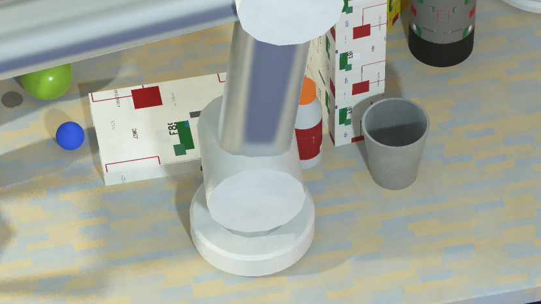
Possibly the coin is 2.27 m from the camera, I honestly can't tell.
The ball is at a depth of 2.84 m.
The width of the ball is 0.03 m.
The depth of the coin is 2.92 m.
